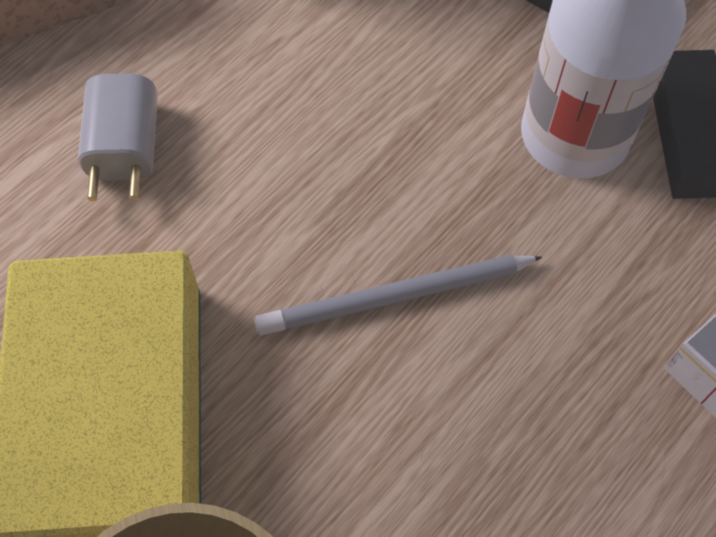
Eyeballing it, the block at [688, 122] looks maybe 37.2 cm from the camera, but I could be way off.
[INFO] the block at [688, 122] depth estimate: 48 cm
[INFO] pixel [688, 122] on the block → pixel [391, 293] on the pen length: 16.4 cm
